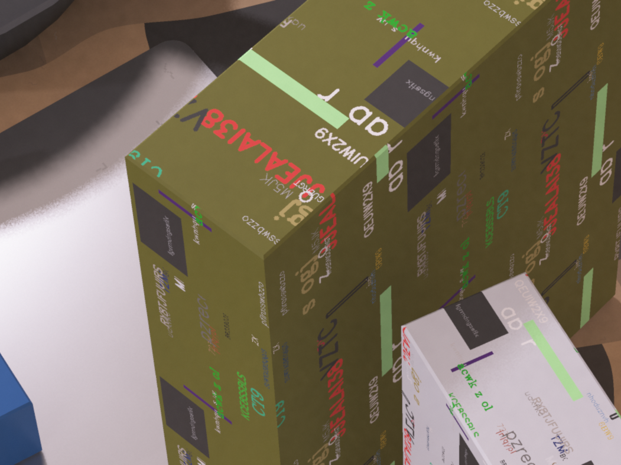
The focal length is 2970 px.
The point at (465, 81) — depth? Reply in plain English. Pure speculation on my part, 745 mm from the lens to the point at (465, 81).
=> The distance between the lens and the point at (465, 81) is 841 mm.
